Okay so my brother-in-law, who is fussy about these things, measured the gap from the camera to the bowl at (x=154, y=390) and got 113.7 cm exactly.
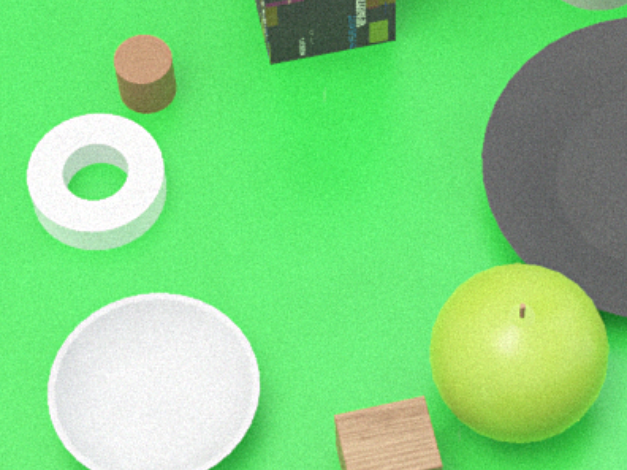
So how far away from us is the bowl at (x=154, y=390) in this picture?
113.7 cm
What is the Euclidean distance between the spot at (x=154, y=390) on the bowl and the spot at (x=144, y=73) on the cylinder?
~15.3 cm
